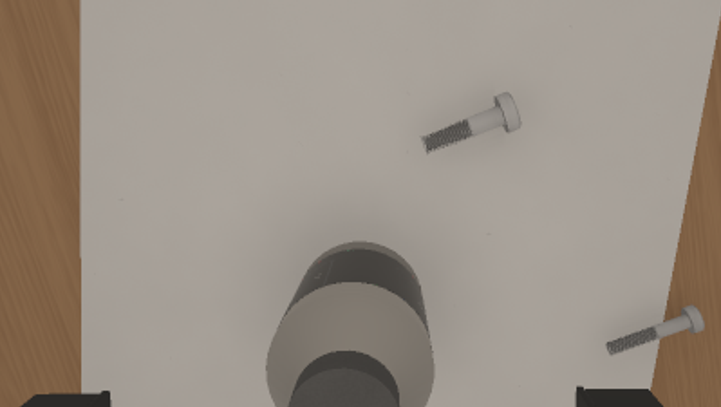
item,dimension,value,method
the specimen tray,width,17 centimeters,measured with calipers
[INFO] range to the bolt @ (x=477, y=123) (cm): 25.7
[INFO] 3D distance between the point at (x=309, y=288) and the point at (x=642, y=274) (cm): 14.6
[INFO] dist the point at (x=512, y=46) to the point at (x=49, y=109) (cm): 18.4
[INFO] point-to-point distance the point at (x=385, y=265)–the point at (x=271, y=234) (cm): 5.8
